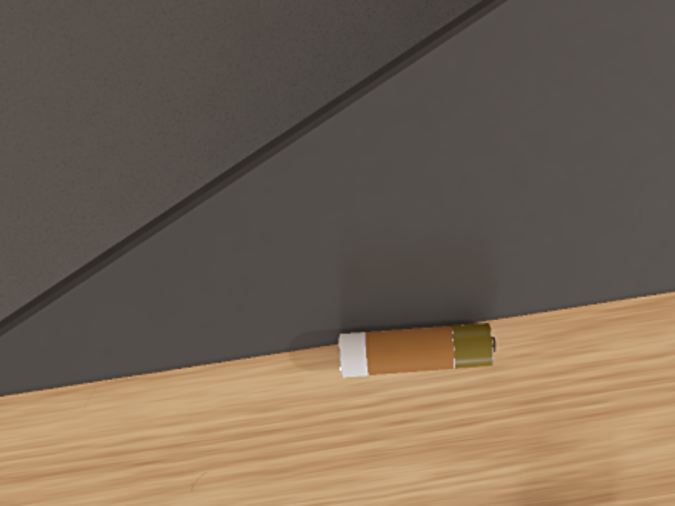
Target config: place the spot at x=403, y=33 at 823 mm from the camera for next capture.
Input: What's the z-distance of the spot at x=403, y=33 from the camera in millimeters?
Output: 1053 mm
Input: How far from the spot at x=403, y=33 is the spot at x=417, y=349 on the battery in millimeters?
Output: 754 mm
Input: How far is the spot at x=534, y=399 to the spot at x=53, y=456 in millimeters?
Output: 167 mm
